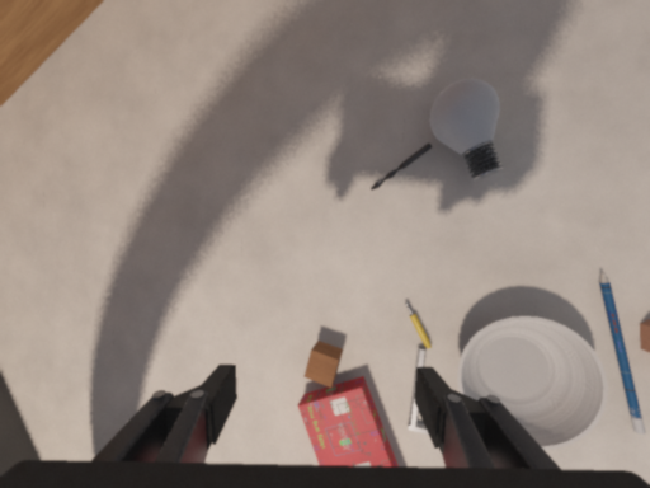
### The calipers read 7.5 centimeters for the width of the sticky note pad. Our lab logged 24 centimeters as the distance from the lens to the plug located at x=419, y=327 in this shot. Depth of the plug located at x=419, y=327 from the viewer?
24 centimeters

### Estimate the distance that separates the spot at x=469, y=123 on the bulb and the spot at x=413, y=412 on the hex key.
22.9 centimeters

